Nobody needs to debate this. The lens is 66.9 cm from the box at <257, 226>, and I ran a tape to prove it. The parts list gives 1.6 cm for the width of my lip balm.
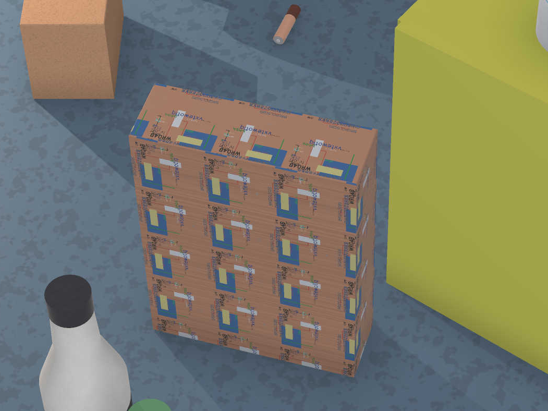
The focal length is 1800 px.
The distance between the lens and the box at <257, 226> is 66.9 cm.
